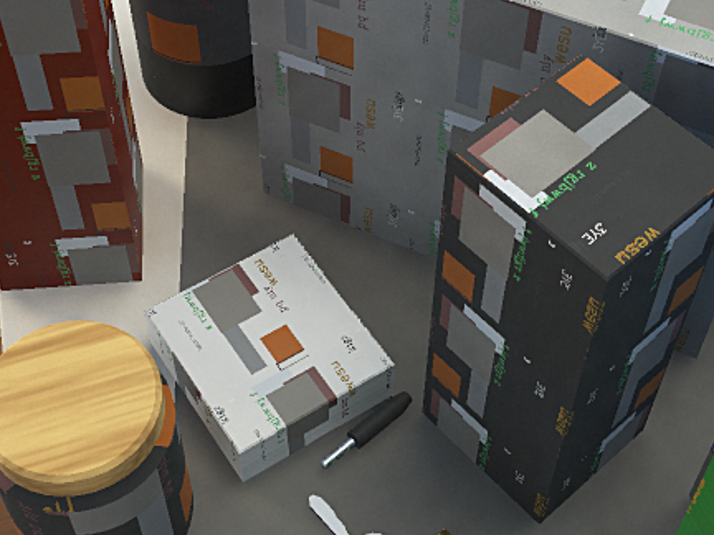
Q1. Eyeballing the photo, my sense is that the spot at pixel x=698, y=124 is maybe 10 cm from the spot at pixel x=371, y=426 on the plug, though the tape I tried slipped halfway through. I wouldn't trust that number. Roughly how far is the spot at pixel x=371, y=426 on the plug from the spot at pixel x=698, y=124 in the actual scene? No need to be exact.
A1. 19 cm.

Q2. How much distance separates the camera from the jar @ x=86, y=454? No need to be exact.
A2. 48 cm.

